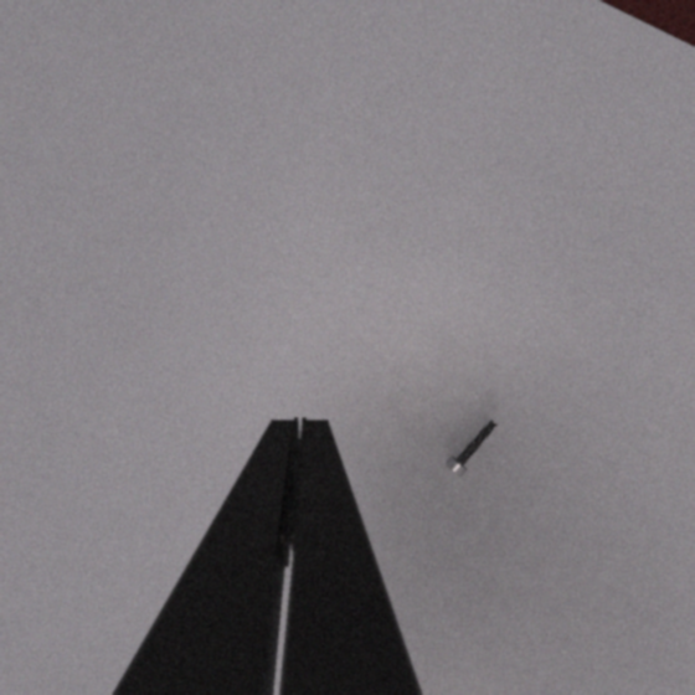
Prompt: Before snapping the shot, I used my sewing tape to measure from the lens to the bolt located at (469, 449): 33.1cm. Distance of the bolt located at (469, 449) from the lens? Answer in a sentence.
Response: Measured from the camera, the bolt located at (469, 449) is 33.1cm away.

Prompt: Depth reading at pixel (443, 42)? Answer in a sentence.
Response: Measured from the camera, pixel (443, 42) is 34.2cm away.

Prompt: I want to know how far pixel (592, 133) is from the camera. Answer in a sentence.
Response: Pixel (592, 133) has a depth from the camera of 32.5cm.

